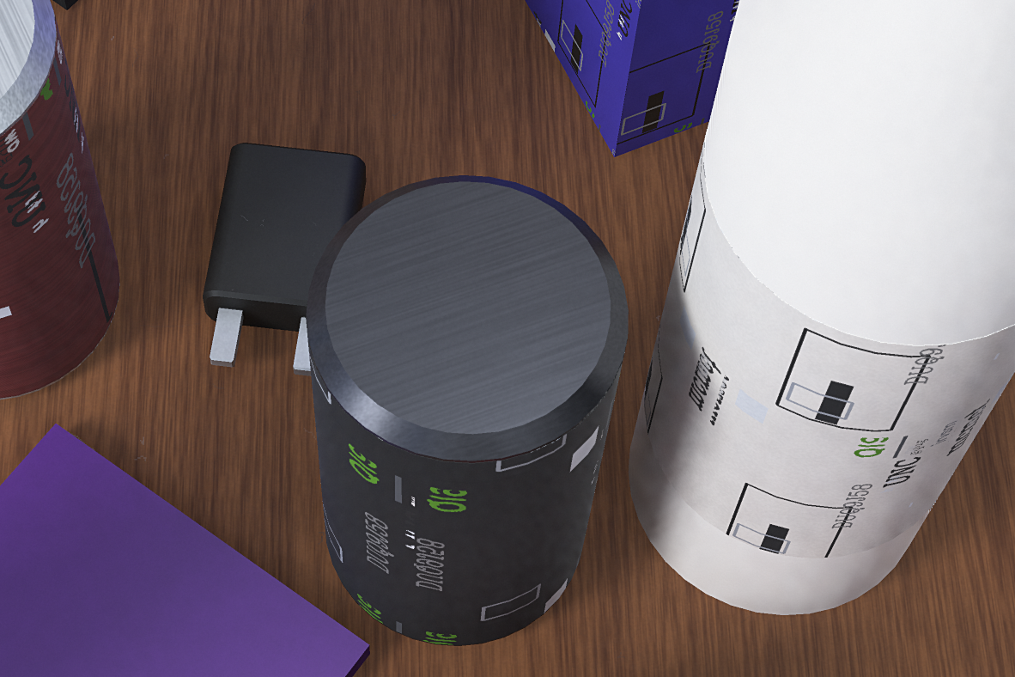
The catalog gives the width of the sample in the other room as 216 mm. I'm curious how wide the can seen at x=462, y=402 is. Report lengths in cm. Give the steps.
Depth ≈ 42.5 cm
Endpoints: (315, 423), (614, 396)
Apparent span = √((614 - 315)² + (423 - 396)²) = 300 px
Focal length ≈ 2050 px
True span = depth × apparent span / focal length = 42.5 × 300 / 2050 = 6.2 cm
